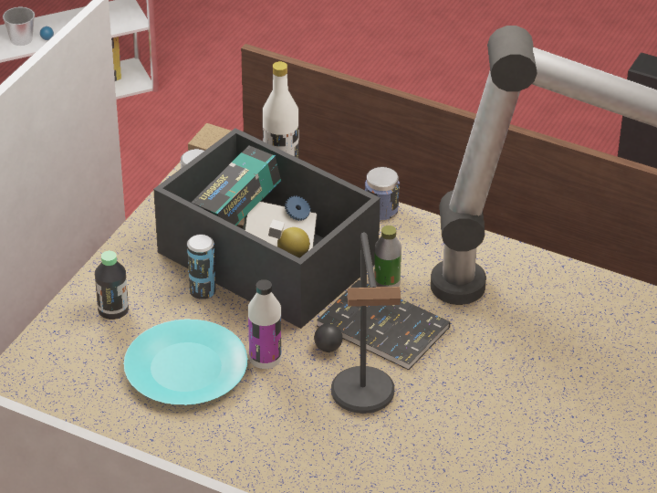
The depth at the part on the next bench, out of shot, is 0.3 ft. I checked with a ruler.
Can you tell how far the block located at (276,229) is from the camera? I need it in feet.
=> 13.3 ft
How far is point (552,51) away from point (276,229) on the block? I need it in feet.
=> 7.5 ft
